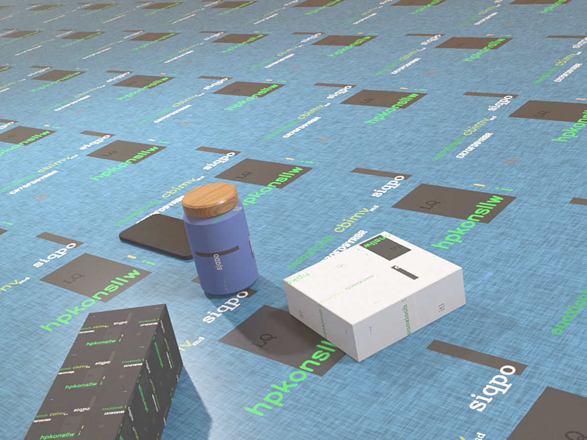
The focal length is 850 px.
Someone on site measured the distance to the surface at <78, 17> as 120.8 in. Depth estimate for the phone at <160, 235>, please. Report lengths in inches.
47.9 in
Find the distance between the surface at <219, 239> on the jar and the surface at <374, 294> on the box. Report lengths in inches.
8.4 in
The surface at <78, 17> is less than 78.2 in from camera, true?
no
